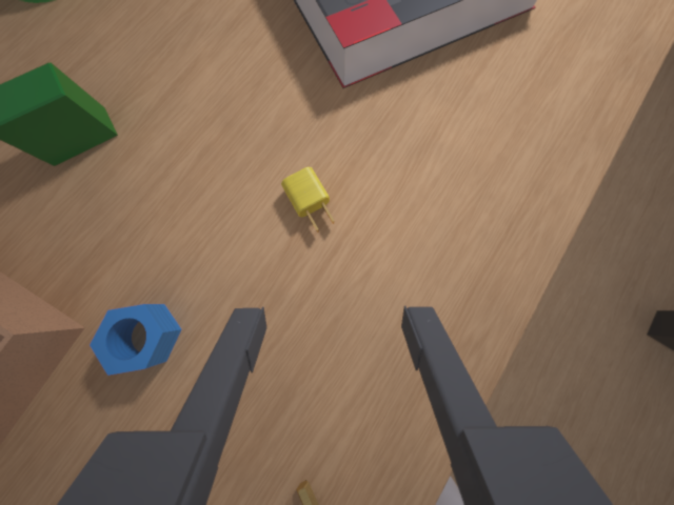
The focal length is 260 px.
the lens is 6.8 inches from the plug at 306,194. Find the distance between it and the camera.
6.8 inches.
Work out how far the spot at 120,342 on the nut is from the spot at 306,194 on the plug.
5.8 inches.
